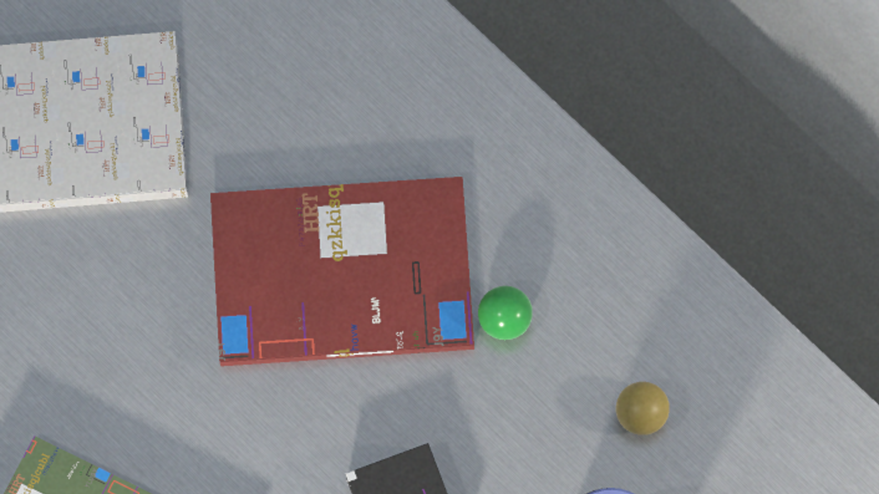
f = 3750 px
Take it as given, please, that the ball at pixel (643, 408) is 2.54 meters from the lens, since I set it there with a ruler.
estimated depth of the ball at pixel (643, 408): 2.54 meters
